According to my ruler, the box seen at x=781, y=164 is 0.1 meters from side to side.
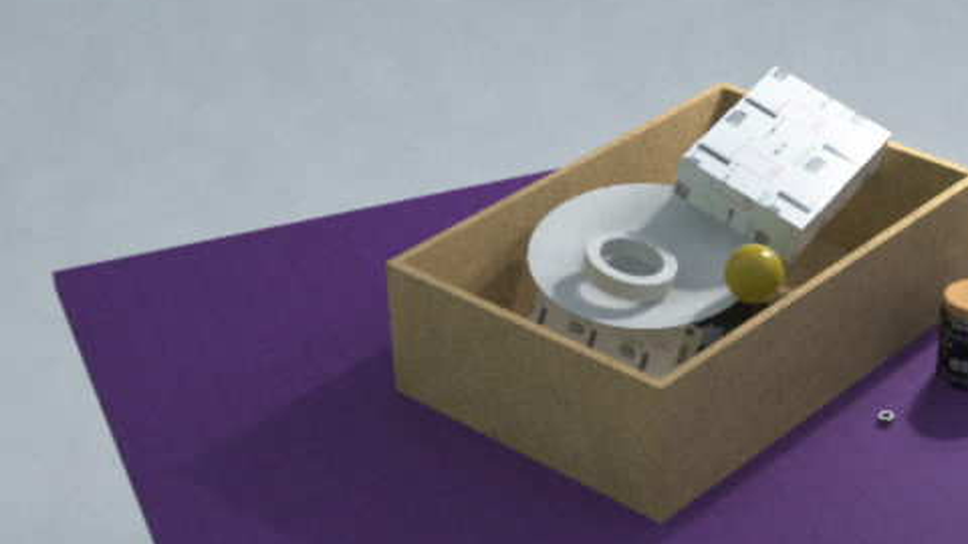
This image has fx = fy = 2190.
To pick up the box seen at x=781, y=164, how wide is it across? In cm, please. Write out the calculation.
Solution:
Real size ≈ 10.0 cm, as given
So the width is 10.0 cm.
